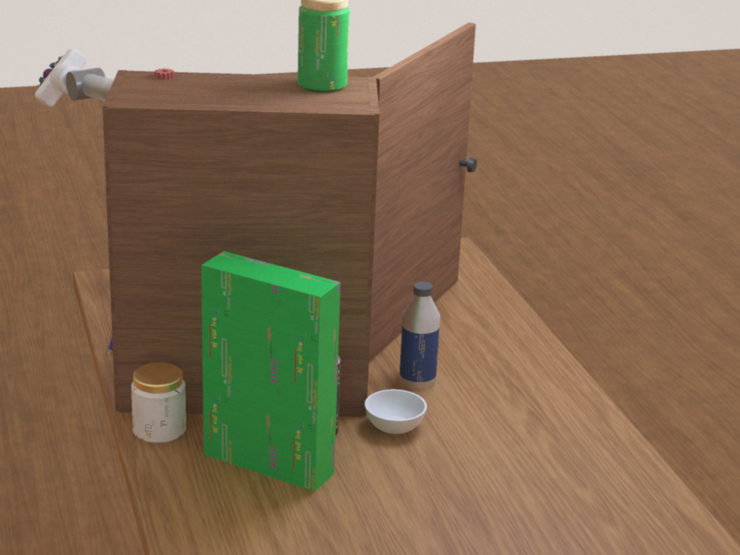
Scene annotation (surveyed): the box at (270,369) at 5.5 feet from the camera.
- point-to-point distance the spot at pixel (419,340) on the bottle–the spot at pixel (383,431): 0.5 feet
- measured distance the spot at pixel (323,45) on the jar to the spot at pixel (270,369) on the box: 1.3 feet
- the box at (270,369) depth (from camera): 5.5 feet
